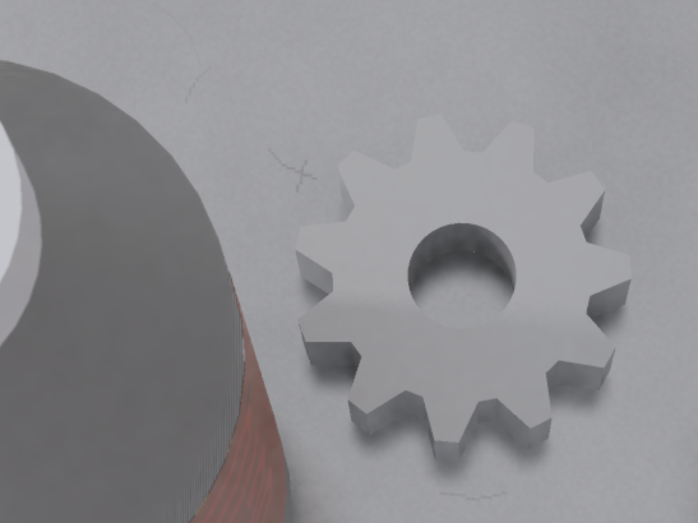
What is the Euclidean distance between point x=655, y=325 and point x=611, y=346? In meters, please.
0.018 metres.

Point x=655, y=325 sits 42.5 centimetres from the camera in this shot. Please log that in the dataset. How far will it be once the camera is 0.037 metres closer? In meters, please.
0.388 metres.

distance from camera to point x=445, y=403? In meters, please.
0.407 metres.

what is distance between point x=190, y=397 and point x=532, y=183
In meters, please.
0.121 metres.

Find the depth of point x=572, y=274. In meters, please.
0.411 metres.

